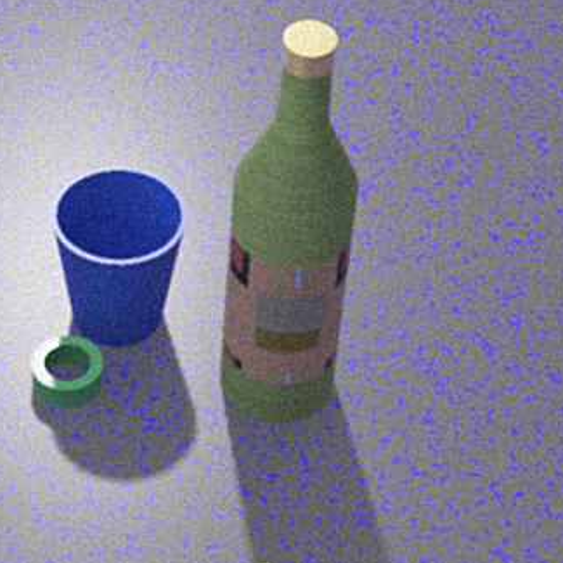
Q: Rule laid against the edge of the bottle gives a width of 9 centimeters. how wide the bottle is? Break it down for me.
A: True size = 9.0 cm, as given
No estimate is needed, so the answer is 9.0 cm.
